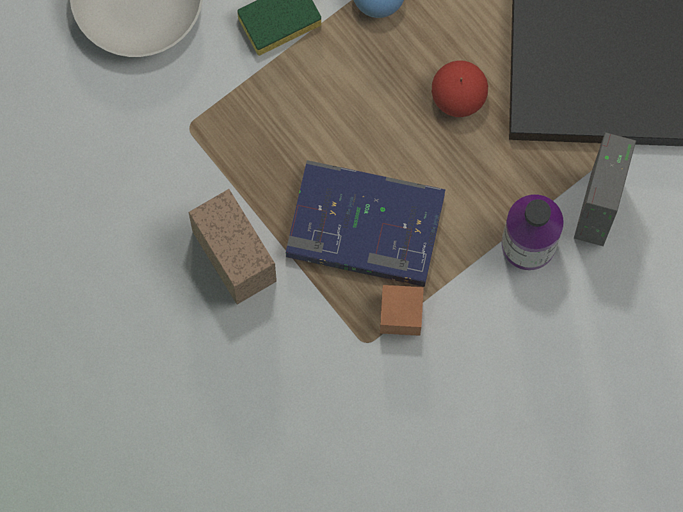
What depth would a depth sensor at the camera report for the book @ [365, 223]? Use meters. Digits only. 3.3
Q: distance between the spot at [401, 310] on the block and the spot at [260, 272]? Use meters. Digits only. 0.18
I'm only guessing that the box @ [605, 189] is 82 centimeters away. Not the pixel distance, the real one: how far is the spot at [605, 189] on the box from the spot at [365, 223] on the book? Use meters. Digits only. 0.31
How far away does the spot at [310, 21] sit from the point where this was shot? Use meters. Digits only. 3.36
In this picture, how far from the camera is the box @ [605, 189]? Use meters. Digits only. 3.16
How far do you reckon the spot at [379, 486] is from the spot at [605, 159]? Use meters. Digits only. 0.48
